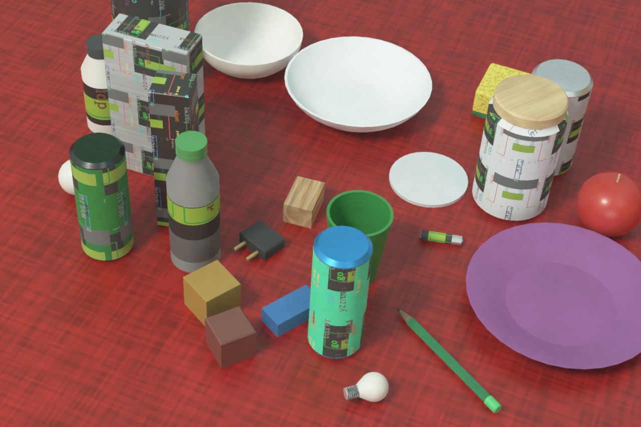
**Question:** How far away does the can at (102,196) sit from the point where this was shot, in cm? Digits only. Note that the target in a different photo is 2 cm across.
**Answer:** 109.4

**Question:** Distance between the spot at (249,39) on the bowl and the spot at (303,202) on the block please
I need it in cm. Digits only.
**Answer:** 32.6

